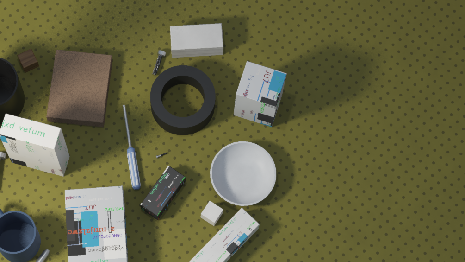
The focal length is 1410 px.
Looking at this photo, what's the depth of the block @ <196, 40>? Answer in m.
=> The range from the camera to the block @ <196, 40> is 2.5 m.
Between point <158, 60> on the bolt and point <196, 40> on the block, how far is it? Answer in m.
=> A string stretched from point <196, 40> on the block to point <158, 60> on the bolt would measure 0.08 m.
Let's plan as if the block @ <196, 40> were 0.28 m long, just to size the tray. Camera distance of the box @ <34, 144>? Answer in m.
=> The range from the camera to the box @ <34, 144> is 2.3 m.
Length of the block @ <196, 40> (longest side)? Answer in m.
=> The longest visible dimension of the block @ <196, 40> is 0.09 m.
